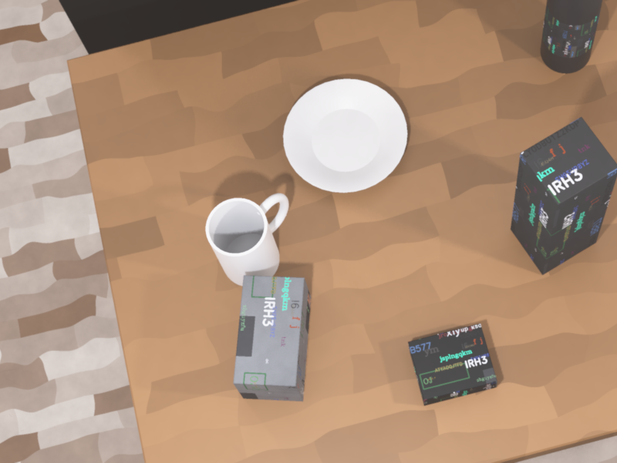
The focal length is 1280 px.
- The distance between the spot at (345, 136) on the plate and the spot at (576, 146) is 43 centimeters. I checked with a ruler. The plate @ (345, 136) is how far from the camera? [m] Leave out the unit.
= 1.89
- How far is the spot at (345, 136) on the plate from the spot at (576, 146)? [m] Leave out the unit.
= 0.43
